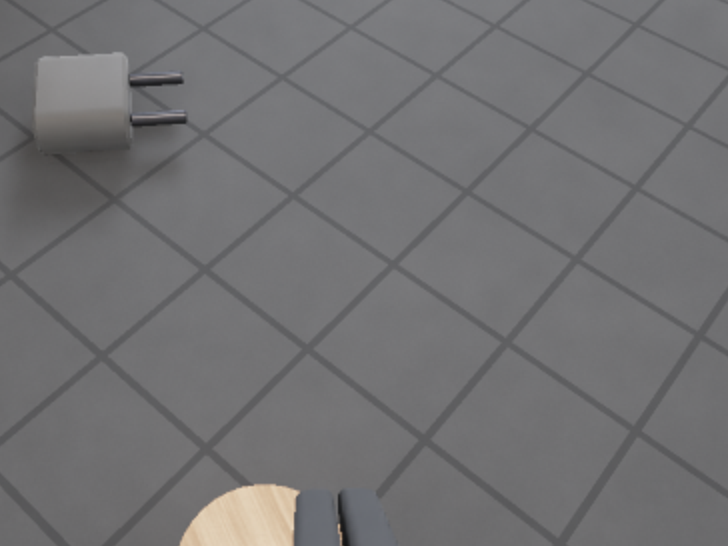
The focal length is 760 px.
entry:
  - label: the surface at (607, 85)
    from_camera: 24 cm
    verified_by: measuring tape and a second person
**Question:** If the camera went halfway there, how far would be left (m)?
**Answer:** 0.12 metres

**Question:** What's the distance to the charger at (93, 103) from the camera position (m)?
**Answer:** 0.191 metres

